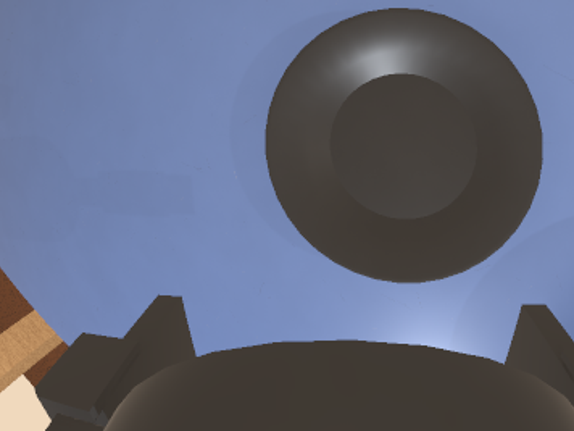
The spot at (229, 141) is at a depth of 23 centimetres.
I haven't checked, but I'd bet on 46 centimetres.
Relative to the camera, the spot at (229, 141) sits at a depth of 23 centimetres.
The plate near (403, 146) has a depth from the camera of 18 centimetres.
